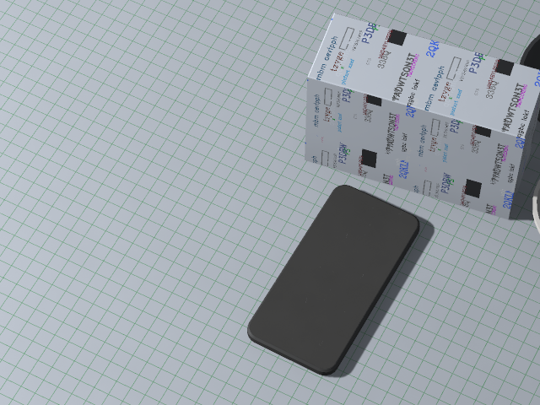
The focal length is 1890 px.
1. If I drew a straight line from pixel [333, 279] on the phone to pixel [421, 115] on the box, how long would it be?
Roughly 0.14 m.
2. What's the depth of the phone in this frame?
Estimated at 1.36 m.
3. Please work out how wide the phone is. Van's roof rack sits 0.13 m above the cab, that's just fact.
Looks like 0.07 m.
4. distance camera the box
Its depth is about 1.33 m.
